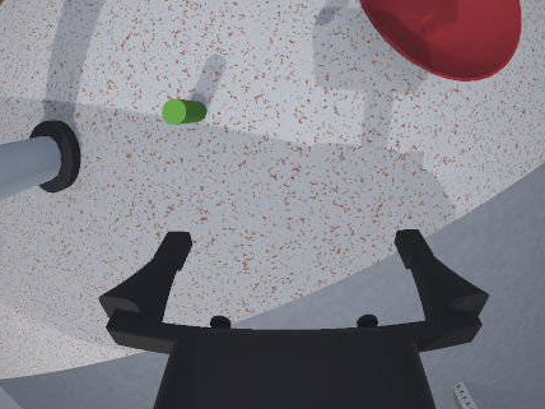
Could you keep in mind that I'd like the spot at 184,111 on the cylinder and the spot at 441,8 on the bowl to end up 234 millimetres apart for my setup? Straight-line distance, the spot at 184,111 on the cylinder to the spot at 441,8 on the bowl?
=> around 289 millimetres
